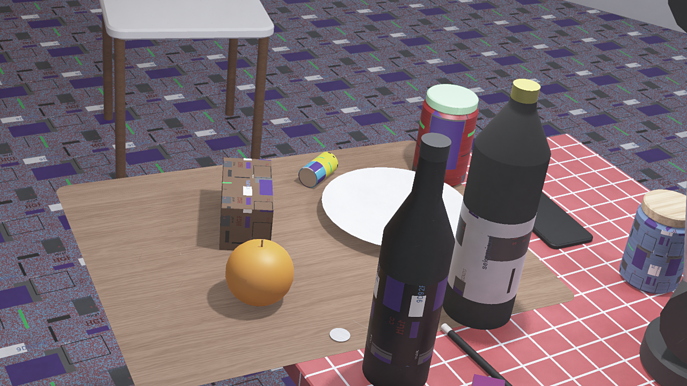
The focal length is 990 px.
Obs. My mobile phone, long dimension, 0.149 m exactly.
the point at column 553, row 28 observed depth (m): 4.169
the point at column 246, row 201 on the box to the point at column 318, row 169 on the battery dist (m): 0.193
